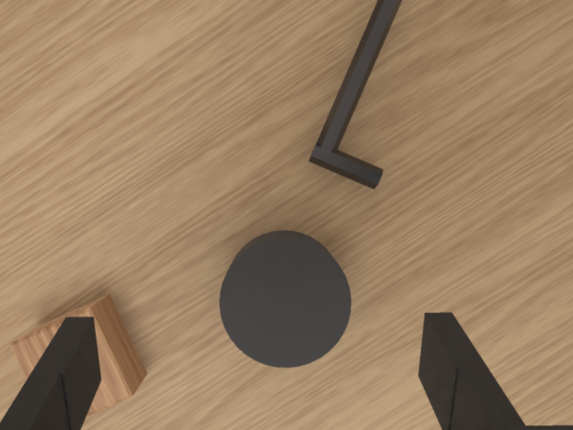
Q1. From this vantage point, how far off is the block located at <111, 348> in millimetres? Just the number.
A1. 224

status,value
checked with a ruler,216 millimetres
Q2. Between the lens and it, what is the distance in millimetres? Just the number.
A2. 216

